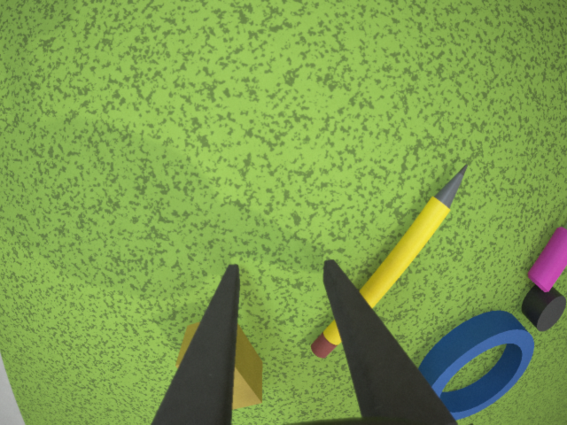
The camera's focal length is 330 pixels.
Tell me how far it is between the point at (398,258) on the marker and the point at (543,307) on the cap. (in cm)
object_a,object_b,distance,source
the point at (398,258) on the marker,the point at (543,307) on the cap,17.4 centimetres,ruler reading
17.4 centimeters.
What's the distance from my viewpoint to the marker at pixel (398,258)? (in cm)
21.3 centimeters.
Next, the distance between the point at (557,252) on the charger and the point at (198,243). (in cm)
29.9 centimeters.
